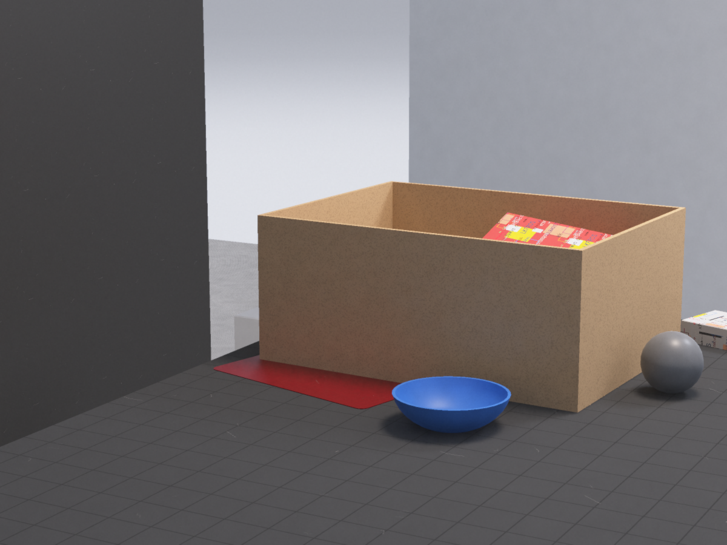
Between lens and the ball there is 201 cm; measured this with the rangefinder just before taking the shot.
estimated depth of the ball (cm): 201
